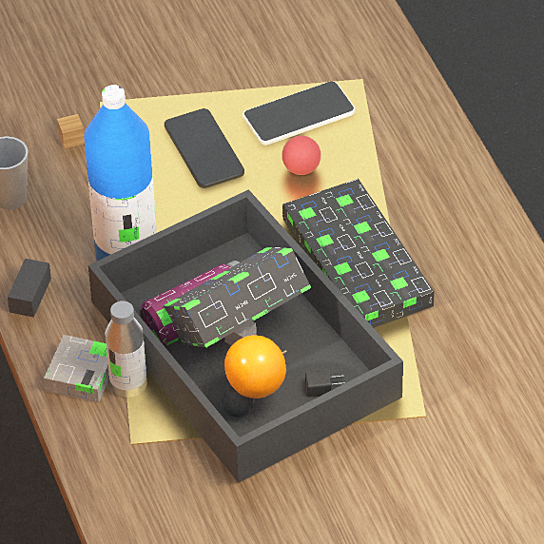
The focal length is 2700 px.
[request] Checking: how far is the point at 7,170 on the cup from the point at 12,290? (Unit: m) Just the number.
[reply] 0.19
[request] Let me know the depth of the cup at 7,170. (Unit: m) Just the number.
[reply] 3.8
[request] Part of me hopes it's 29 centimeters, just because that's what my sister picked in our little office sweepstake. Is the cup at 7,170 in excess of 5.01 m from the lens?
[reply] nope
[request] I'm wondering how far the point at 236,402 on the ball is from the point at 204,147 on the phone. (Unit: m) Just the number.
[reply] 0.51
